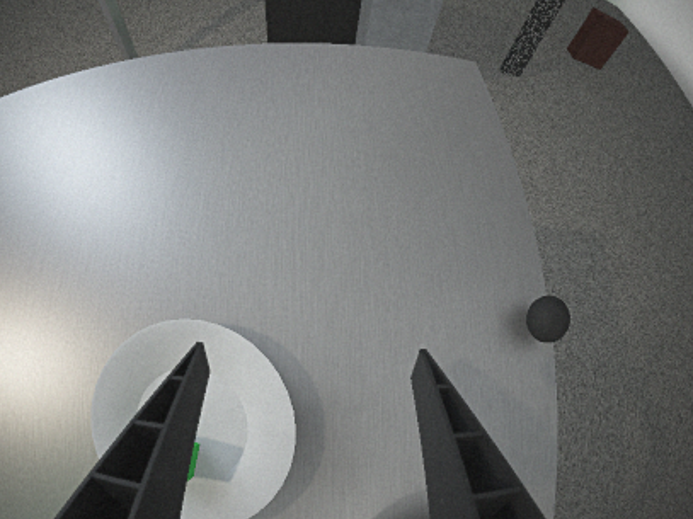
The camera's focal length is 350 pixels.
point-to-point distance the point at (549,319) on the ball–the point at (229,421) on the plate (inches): 10.1
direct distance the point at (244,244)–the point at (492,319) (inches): 8.5
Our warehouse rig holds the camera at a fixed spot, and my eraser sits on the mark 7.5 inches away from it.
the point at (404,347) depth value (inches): 10.4
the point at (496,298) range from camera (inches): 11.3
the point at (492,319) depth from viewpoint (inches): 11
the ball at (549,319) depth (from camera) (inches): 9.8
